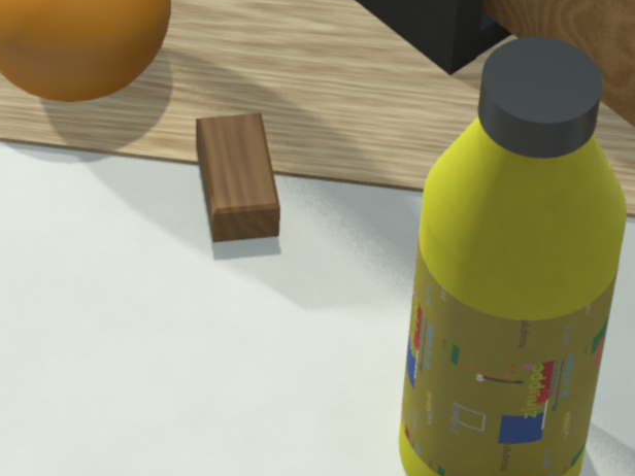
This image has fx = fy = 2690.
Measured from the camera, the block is 83 centimeters away.
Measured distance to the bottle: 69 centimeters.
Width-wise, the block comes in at 2 centimeters.
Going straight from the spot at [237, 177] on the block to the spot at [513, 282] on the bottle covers 16 centimeters.
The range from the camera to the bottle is 69 centimeters.
